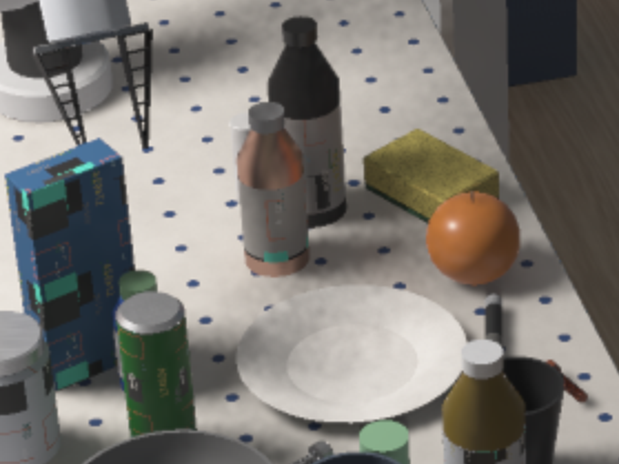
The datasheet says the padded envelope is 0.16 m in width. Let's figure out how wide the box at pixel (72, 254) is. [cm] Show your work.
Depth ~ 234.4 cm
Opposite edges: (18, 273), (132, 257)
Apparent size = sqrt((132 - 18)**2 + (273 - 257)**2) = 115 px
Focal length ~ 2930 px
Real size = depth * apparent size / focal length = 234.4 * 115 / 2930 = 9.2 cm
